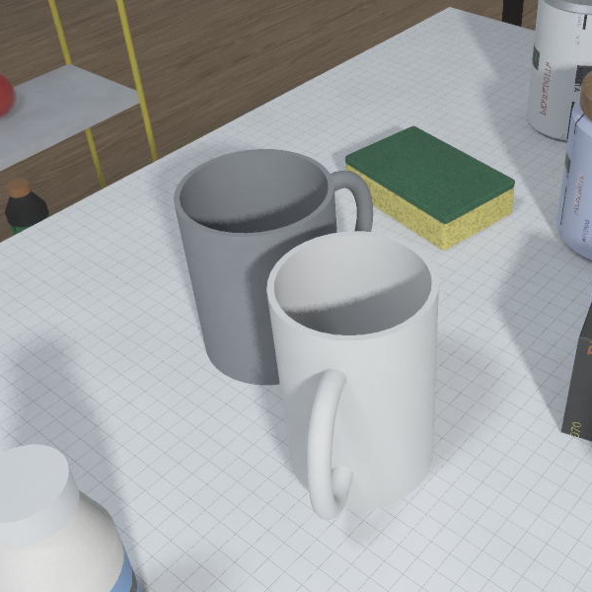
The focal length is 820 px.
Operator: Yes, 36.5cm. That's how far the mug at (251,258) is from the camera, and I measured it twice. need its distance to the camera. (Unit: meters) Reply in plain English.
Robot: The camera is separated from the mug at (251,258) by 0.365 meters.
